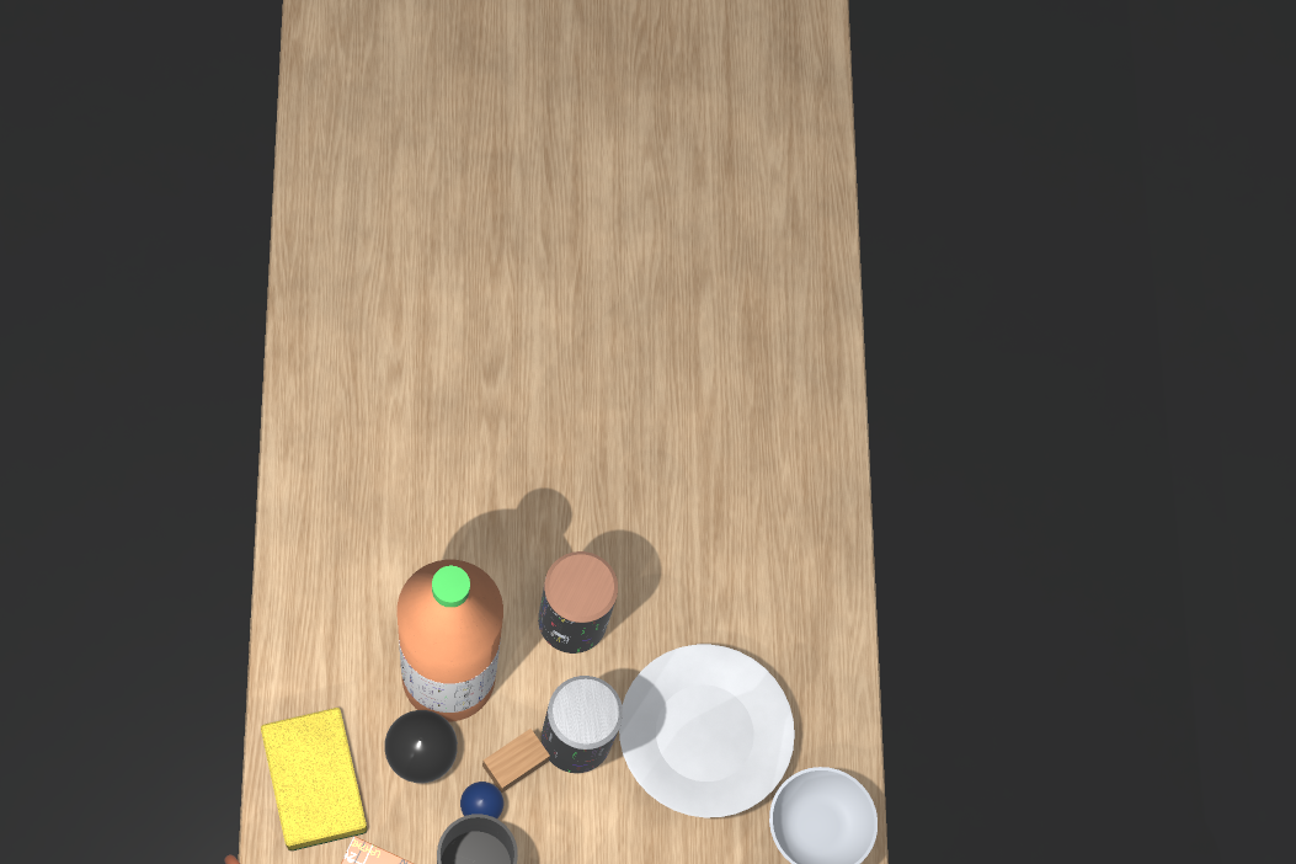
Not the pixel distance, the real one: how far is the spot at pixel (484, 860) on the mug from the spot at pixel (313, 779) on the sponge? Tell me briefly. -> 0.17 metres or so.
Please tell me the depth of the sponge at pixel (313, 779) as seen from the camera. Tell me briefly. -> Roughly 1.75 metres from the viewpoint.
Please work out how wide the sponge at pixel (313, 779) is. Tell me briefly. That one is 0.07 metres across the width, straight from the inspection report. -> It's 0.07 metres, as stated.
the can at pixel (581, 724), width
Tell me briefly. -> 0.06 metres
